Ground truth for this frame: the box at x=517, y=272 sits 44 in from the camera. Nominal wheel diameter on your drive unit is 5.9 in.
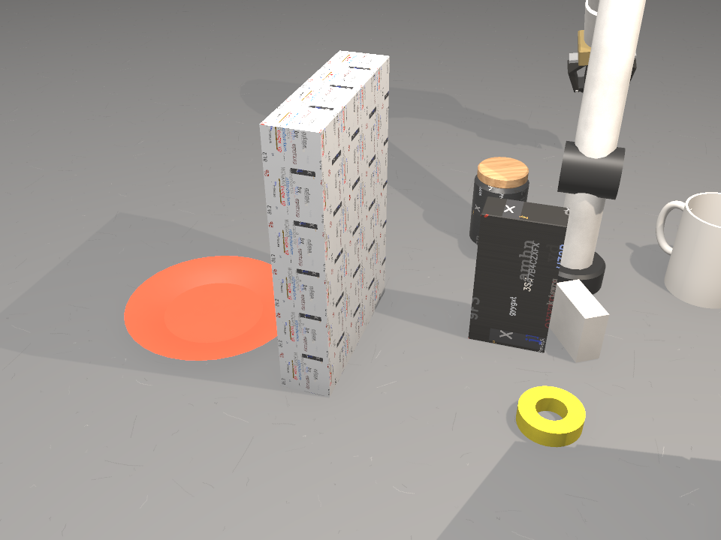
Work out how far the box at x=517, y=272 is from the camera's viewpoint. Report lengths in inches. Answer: 44 in
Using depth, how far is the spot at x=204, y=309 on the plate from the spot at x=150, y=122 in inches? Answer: 33.2 in
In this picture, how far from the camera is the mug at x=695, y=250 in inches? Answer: 48.9 in
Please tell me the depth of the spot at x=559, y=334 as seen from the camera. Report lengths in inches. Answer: 47.4 in
